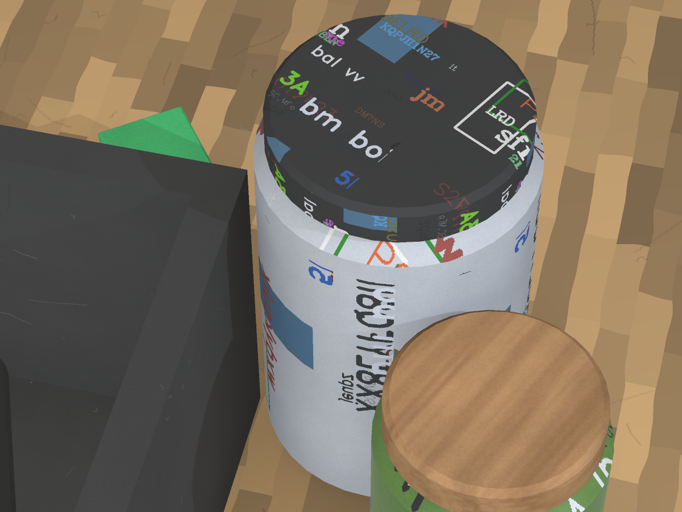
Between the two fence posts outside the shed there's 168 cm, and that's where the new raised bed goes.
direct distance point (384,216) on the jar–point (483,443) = 6.9 cm
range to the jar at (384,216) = 58.5 cm
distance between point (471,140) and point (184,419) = 11.5 cm
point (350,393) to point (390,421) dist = 6.4 cm
